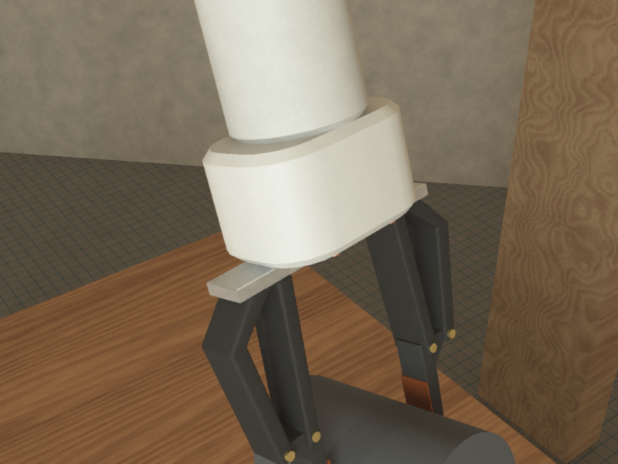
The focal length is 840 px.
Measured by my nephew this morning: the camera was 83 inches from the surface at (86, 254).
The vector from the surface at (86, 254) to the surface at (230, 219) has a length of 75 inches.
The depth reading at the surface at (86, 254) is 83 inches.
